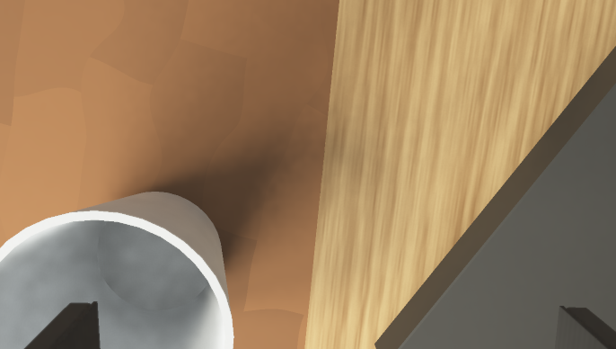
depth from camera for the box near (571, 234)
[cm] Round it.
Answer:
25cm
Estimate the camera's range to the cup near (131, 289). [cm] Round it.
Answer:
27cm
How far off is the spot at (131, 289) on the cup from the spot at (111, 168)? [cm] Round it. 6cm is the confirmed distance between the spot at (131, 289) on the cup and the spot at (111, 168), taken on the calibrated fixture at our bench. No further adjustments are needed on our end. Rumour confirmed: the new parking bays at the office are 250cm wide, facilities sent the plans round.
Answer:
6cm
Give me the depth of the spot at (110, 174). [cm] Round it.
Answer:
27cm
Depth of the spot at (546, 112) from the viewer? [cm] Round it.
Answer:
27cm
